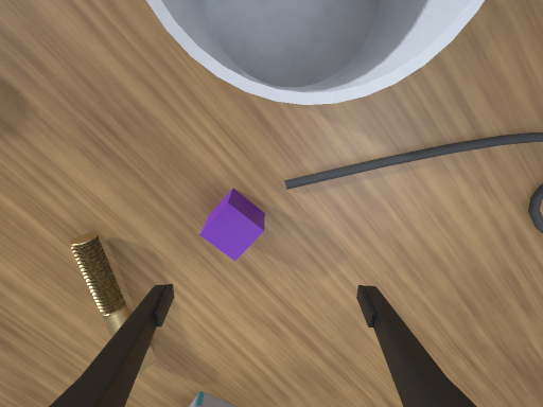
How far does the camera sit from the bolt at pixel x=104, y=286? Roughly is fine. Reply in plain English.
20 cm, roughly.

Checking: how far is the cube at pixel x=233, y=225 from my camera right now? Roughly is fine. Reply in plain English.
About 17 cm from the camera.

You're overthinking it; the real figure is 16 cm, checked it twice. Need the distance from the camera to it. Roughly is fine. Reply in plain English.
It's 16 cm.

